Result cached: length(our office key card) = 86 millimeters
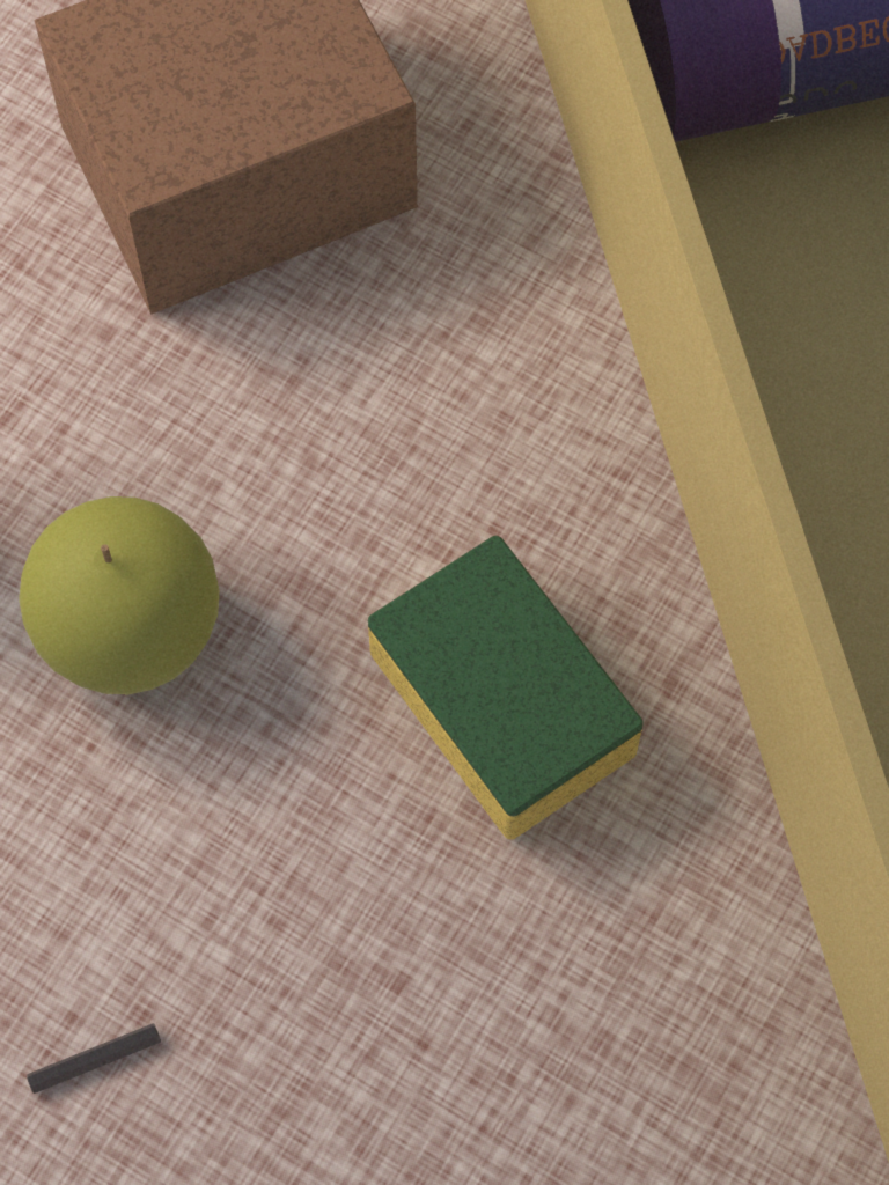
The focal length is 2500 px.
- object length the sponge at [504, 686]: 90 millimeters
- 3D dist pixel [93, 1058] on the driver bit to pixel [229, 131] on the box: 324 millimeters
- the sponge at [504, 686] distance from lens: 845 millimeters
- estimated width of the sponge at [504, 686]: 61 millimeters
